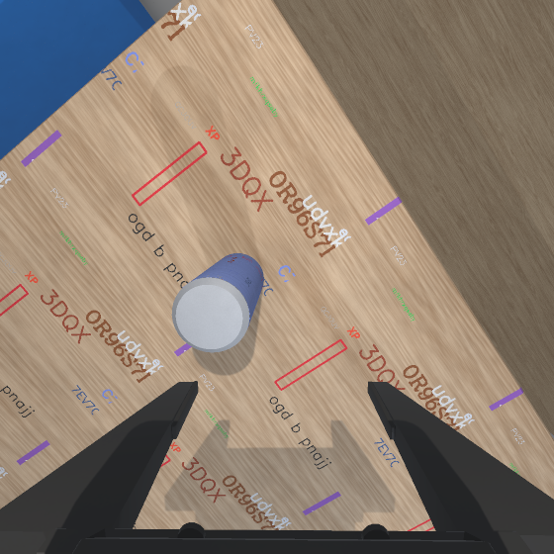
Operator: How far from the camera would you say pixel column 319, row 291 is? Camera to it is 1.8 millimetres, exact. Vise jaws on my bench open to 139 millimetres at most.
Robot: 1.8 millimetres can't be right. It looks like about 361 millimetres.
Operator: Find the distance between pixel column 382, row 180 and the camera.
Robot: Around 337 millimetres.
